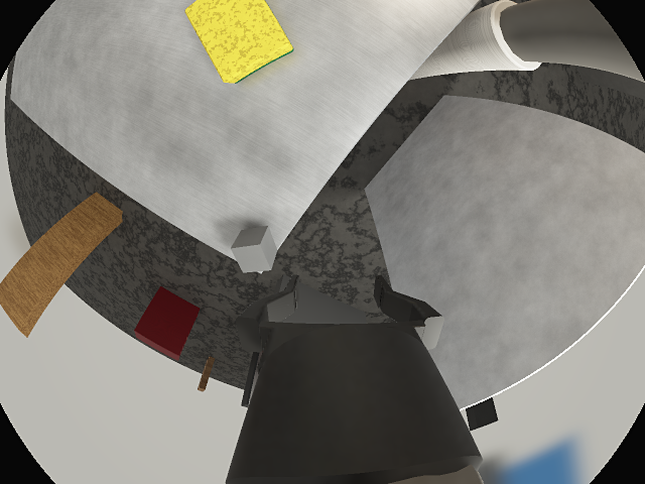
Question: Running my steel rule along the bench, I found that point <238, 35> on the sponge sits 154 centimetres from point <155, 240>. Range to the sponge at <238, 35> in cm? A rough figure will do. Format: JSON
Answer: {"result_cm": 11}

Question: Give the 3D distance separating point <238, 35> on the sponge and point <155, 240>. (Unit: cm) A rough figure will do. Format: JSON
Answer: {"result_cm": 154}

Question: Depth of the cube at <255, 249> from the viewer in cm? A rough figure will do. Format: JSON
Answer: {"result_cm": 23}

